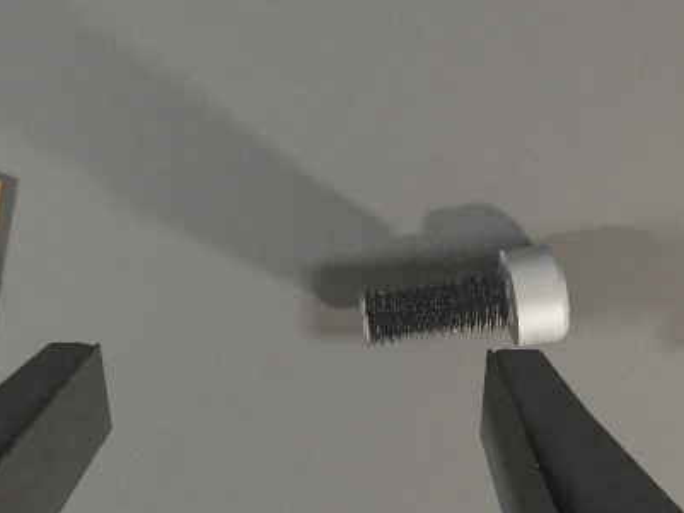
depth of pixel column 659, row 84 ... 12 centimetres
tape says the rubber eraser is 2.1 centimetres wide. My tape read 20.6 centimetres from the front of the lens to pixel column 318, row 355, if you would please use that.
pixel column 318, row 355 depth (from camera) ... 20.6 centimetres
